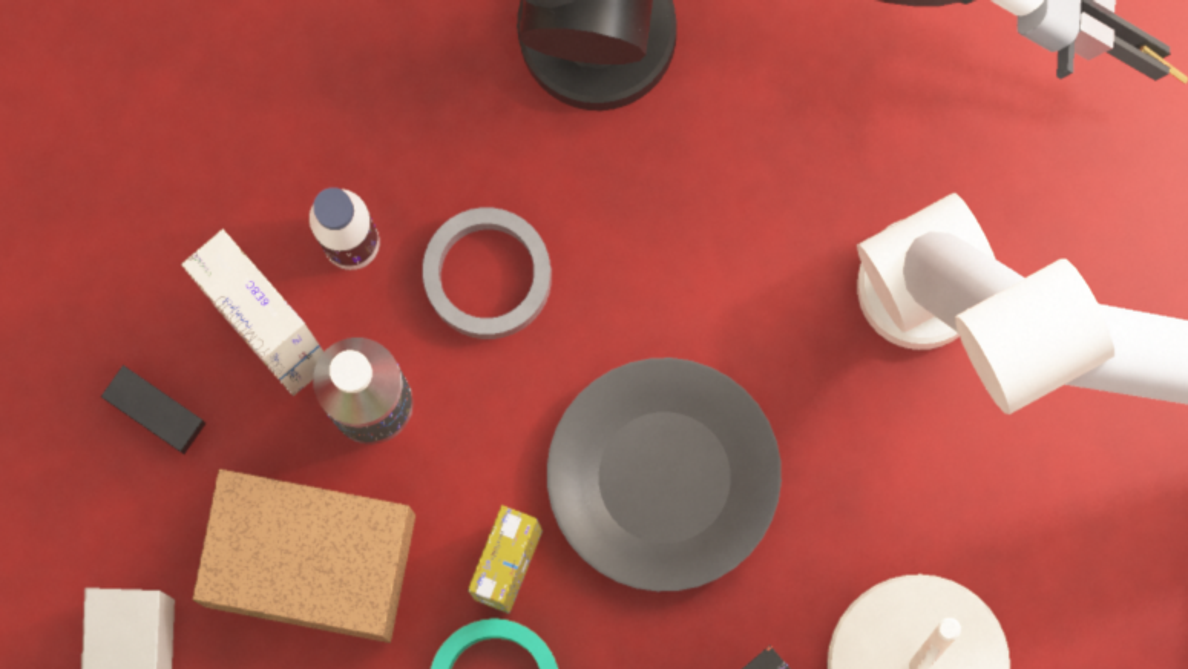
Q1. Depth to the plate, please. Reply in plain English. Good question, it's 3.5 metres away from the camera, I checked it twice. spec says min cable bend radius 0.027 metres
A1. Depth: 3.5 metres.

